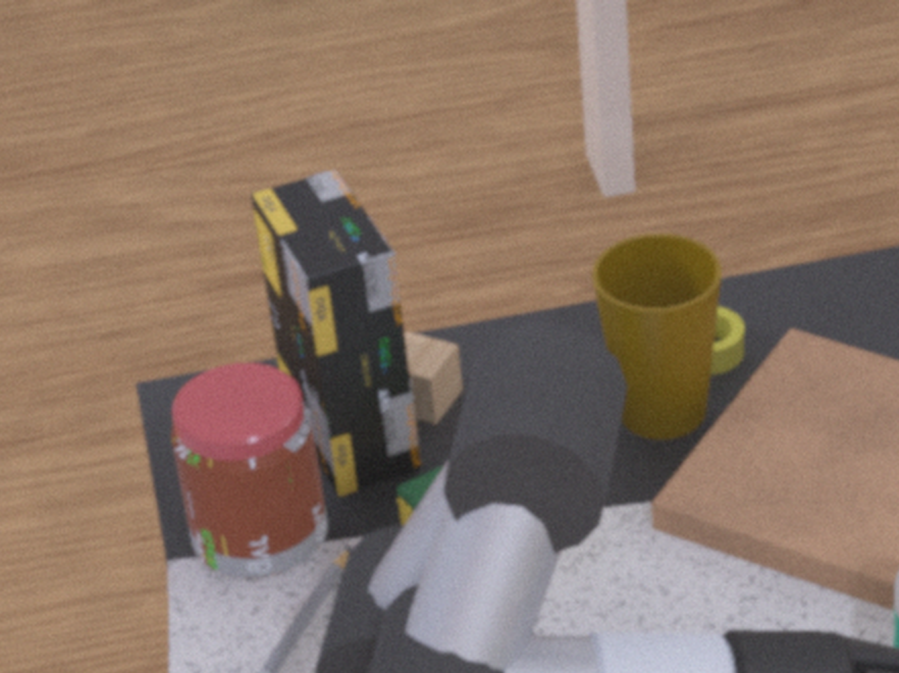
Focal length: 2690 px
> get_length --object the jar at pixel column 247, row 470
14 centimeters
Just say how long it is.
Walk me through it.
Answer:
Real size = 14.0 cm (your figure)
There's nothing to calculate: the length is 14.0 cm.
